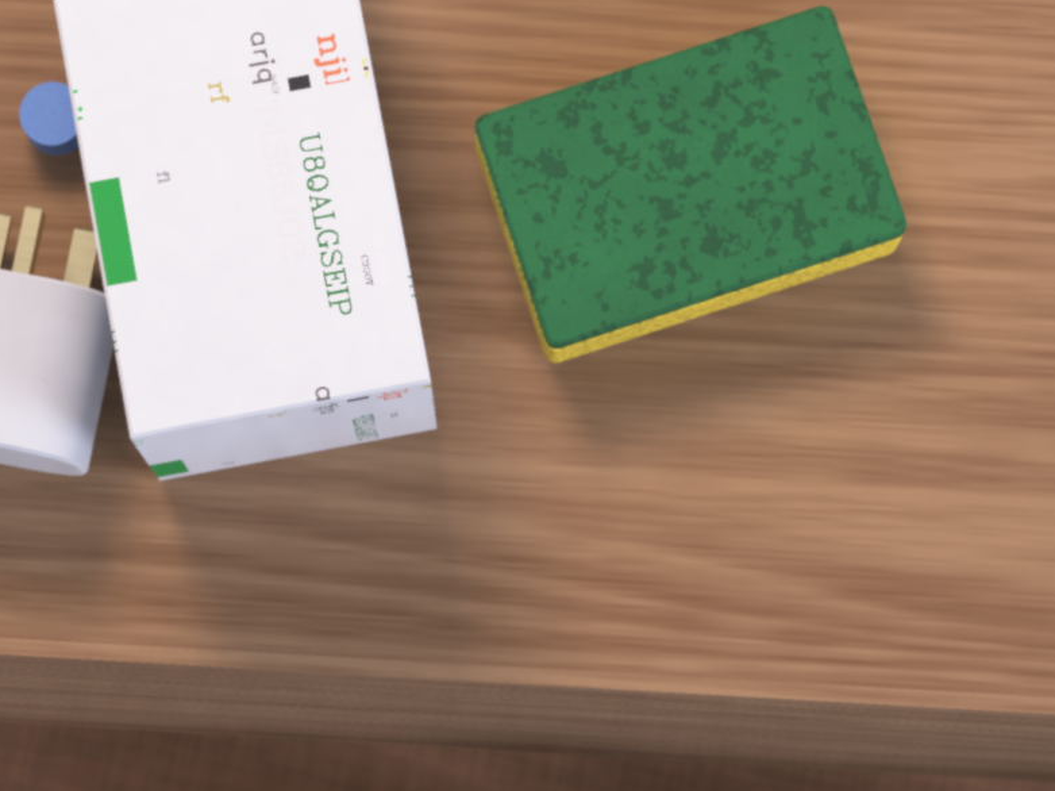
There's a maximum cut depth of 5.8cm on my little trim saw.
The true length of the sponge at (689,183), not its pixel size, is 9.1cm.
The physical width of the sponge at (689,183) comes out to 6.1cm.
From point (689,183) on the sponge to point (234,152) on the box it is 11.7cm.
